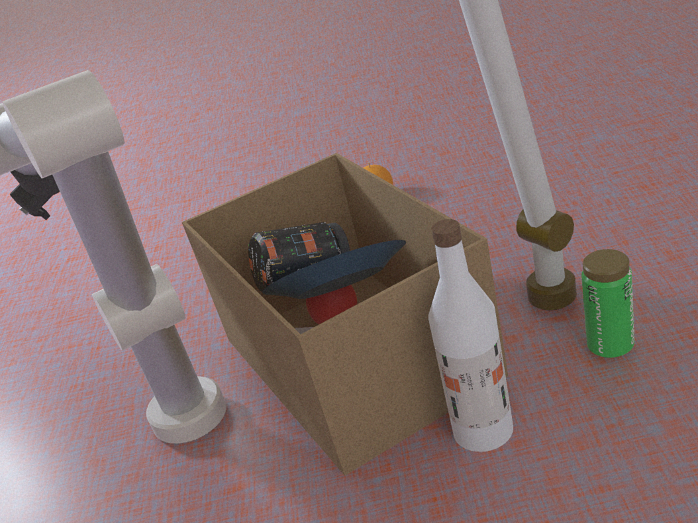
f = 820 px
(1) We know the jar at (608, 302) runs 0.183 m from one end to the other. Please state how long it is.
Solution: 0.183 m.
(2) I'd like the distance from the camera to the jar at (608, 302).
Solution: Roughly 1.304 m.
